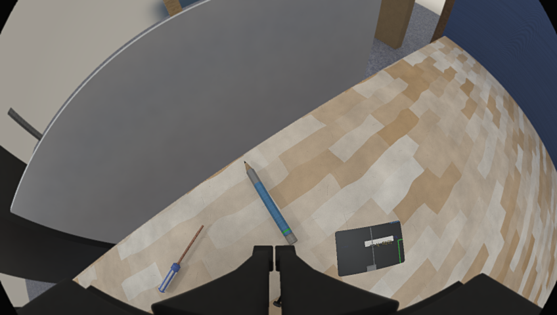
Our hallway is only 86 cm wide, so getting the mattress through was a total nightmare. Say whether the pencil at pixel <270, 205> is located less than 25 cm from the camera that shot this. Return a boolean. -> true
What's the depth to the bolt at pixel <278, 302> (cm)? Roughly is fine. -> 16 cm
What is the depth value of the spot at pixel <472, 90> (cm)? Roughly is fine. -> 27 cm
